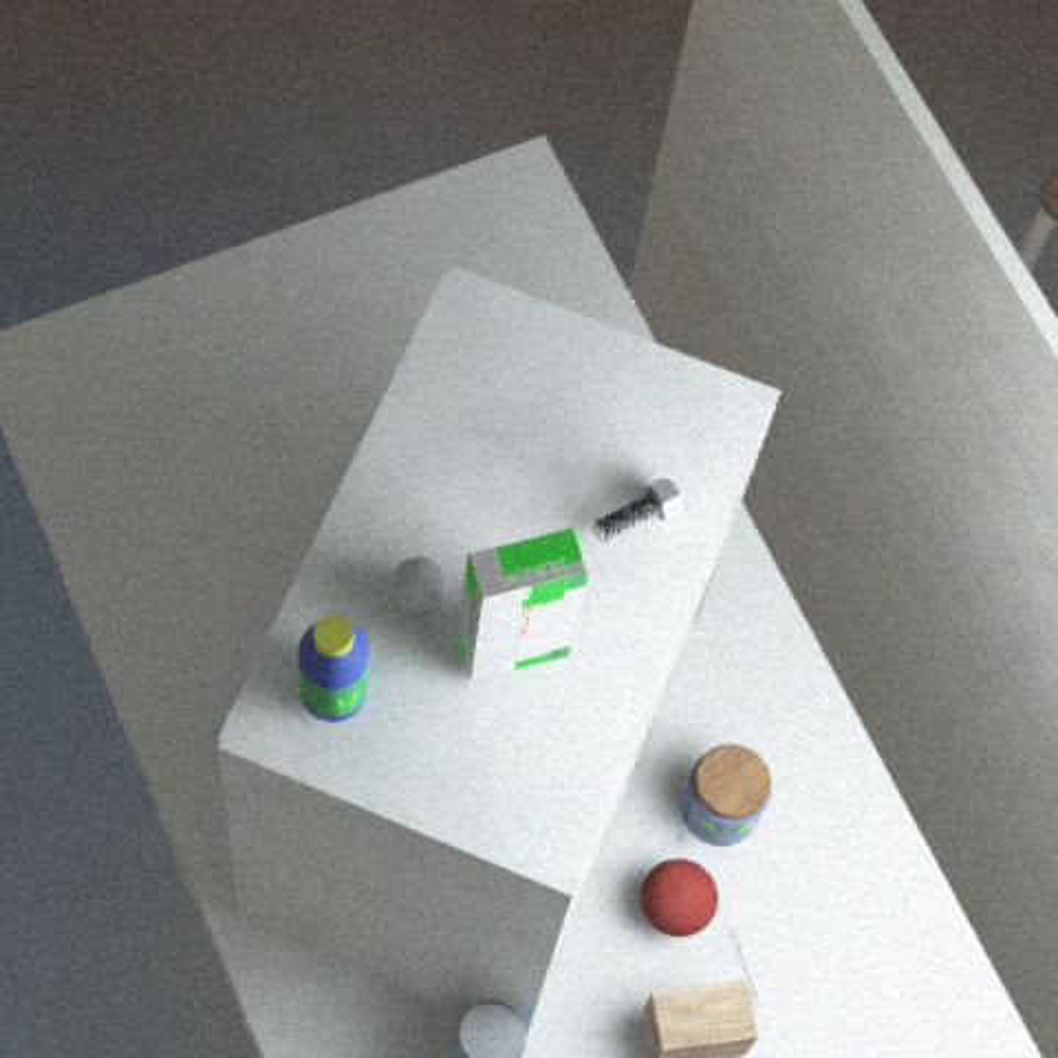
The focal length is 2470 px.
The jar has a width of 0.08 m.
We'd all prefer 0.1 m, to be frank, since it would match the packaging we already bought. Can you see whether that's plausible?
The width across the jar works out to 0.08 m.
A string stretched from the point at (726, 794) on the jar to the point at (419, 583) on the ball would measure 0.56 m.
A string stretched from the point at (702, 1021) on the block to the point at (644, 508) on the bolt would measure 0.57 m.
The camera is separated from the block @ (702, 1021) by 2.33 m.
